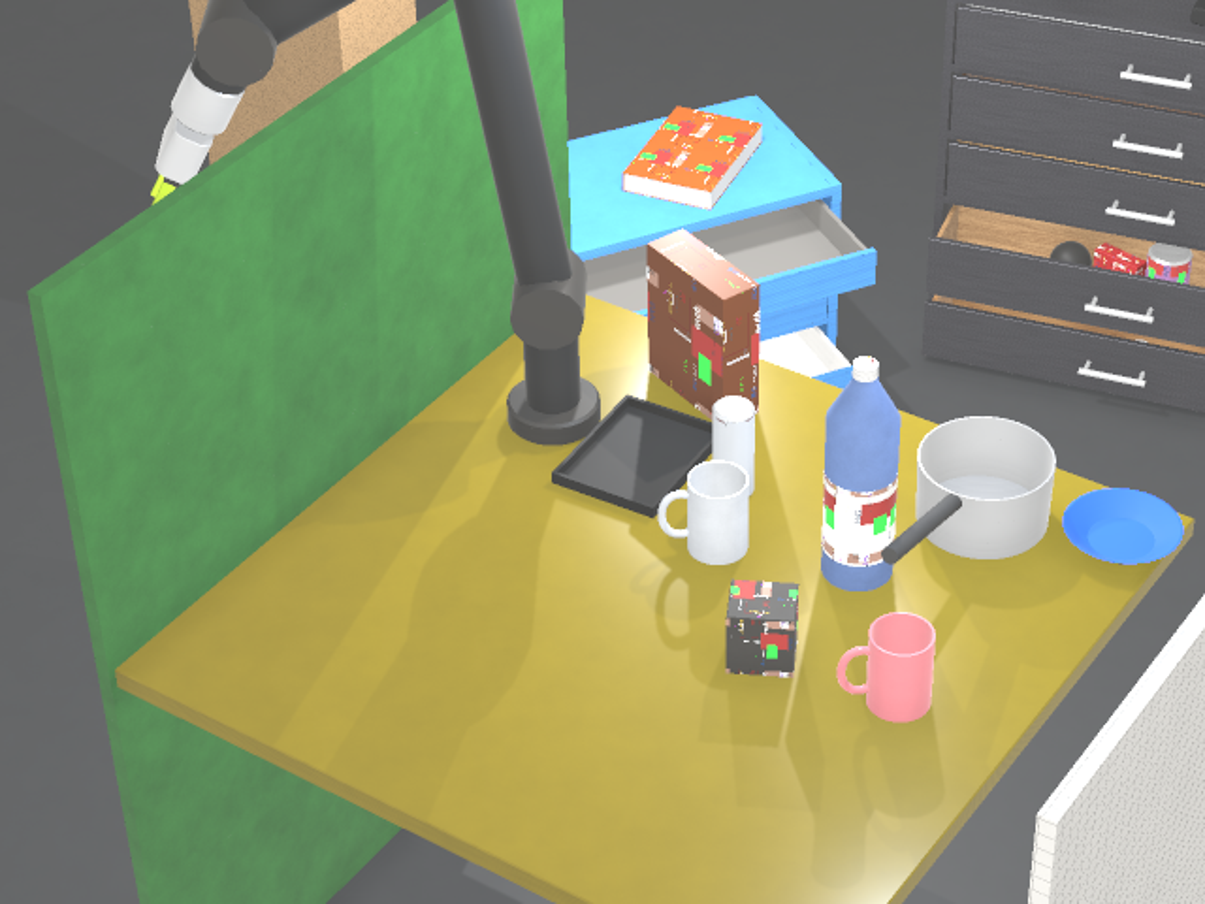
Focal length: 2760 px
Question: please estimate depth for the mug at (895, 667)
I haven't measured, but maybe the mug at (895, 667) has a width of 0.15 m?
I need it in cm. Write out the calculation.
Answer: Actual span ≈ 11.6 cm
Endpoints: (866, 703), (934, 630)
Span in pixels = sqrt((934 - 866)^2 + (703 - 630)^2) = 100 px
Distance from the camera = focal length * actual span / span in pixels = 2760 * 11.6 / 100 = 320.2 cm
